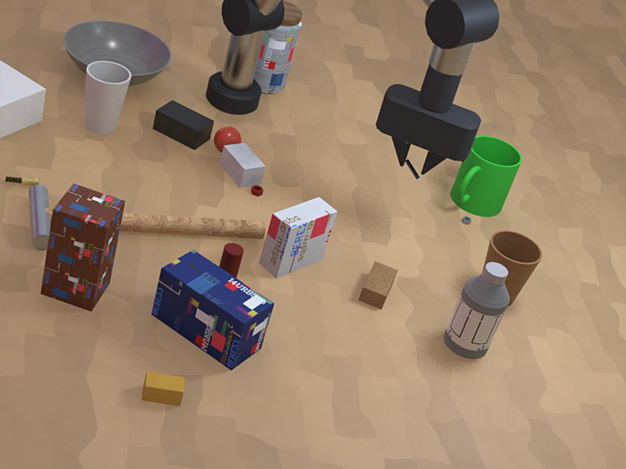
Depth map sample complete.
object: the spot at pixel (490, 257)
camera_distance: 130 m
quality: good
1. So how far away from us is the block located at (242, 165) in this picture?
The camera is 1.76 m from the block located at (242, 165).
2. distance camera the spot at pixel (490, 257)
I think there's been a mix-up: it looks like 1.65 m, not 130 m.
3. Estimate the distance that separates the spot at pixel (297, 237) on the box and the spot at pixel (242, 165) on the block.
0.21 m or so.
